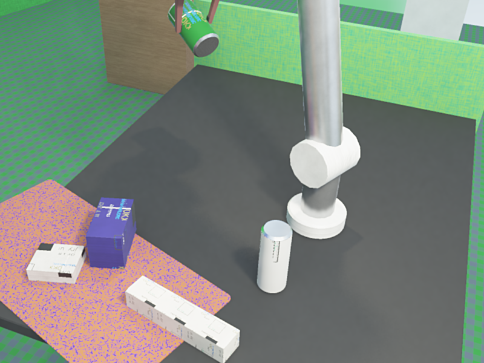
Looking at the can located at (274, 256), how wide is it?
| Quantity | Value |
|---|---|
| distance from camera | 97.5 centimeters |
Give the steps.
Distance from the camera ~ 97.5 cm (your figure)
Edge pixels: (258, 254), (288, 258)
Apparent size = sqrt((288 - 258)**2 + (258 - 254)**2) = 30 px
Focal length ~ 560 px
Real size = distance from the camera * apparent size / focal length = 97.5 * 30 / 560 = 5.2 cm
